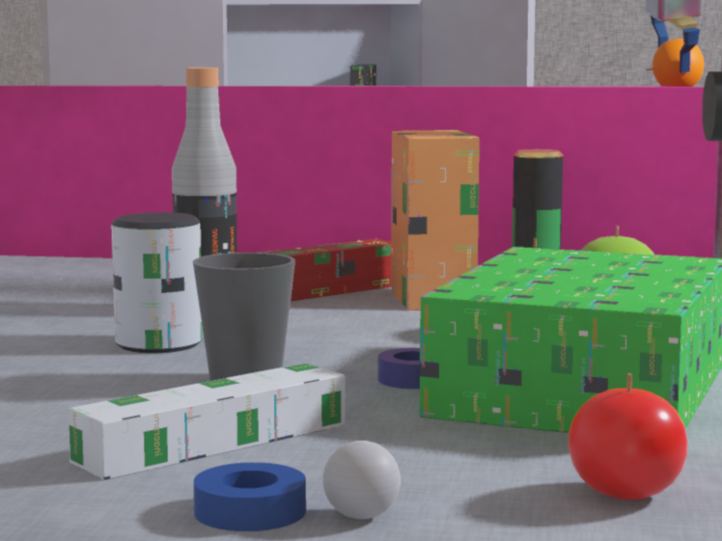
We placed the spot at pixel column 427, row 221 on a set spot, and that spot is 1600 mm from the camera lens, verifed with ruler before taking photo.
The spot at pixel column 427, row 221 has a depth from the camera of 1600 mm.
